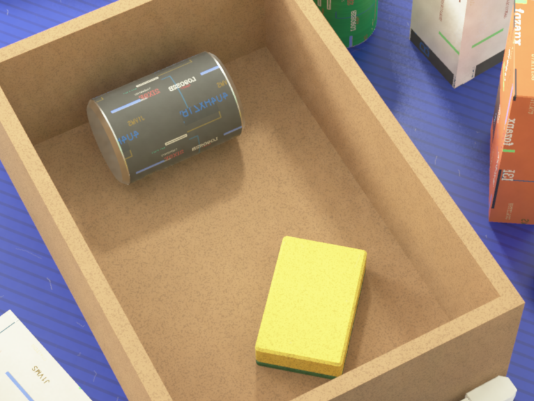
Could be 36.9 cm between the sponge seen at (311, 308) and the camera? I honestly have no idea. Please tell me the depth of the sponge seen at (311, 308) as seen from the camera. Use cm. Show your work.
Actual size ≈ 10.5 cm
Edges: (296, 372), (324, 243)
Size in pixels = sqrt((324 - 296)^2 + (372 - 243)^2) = 132 px
Focal length ≈ 1520 px
Depth = focal length * actual size / size in pixels = 1520 * 10.5 / 132 = 120.9 cm
